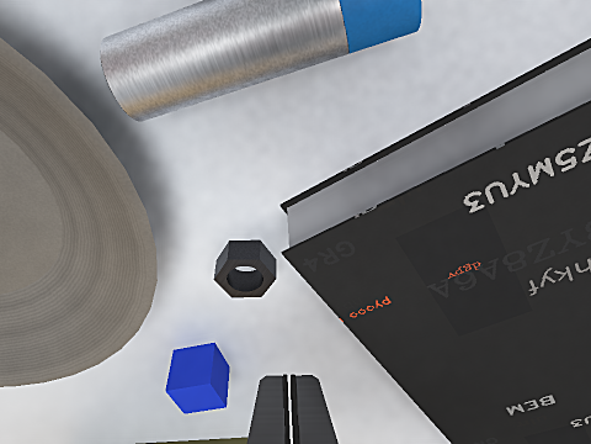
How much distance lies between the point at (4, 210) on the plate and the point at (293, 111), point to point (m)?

0.099 m

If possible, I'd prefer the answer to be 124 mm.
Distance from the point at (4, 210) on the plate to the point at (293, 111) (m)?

0.099 m

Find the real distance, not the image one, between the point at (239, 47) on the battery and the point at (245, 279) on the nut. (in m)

0.091 m

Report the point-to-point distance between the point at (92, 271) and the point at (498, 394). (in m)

0.165 m

